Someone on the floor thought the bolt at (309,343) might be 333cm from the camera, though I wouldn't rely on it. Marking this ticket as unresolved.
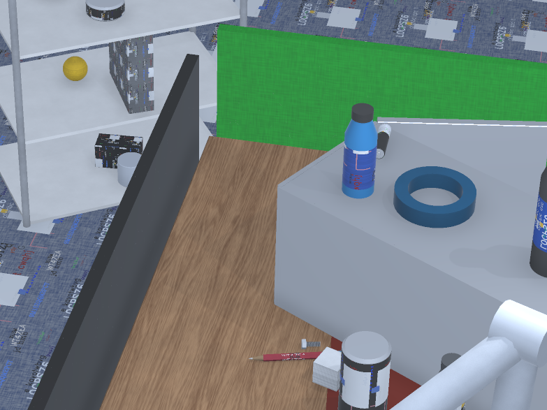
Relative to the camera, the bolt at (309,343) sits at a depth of 266cm.
